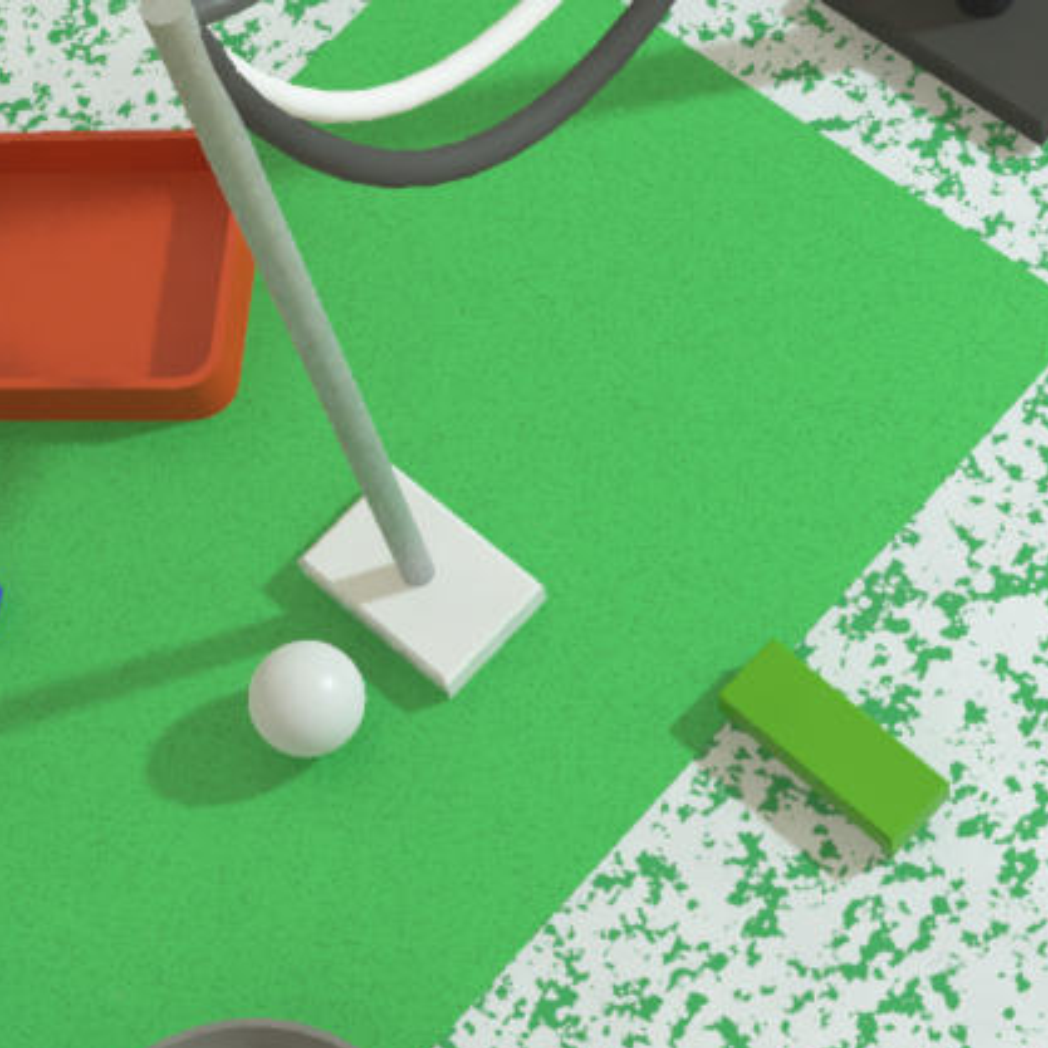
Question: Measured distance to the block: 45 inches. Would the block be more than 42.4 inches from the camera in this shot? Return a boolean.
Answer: true

